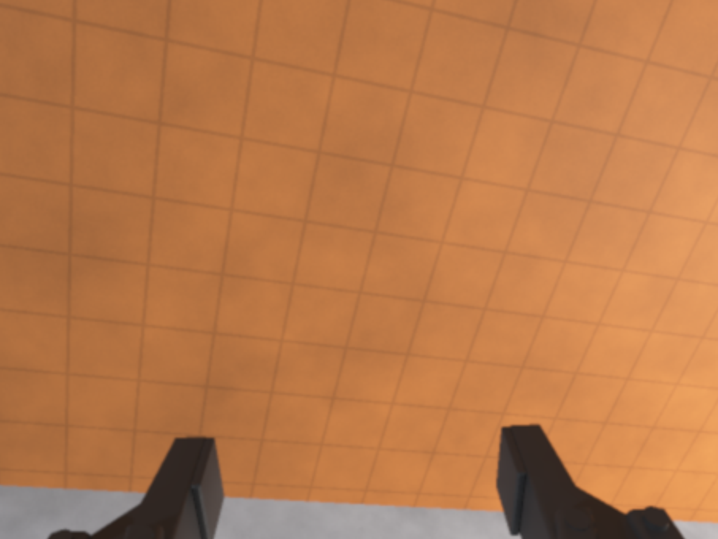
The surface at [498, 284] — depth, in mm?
The range from the camera to the surface at [498, 284] is 276 mm.
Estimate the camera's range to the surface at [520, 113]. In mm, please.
The camera is separated from the surface at [520, 113] by 236 mm.
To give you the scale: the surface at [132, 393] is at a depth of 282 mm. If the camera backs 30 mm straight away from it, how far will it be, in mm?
That would be 312 mm.
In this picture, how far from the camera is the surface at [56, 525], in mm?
The depth at the surface at [56, 525] is 404 mm.
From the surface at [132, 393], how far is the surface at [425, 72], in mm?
The straight-line distance between the surface at [132, 393] and the surface at [425, 72] is 204 mm.
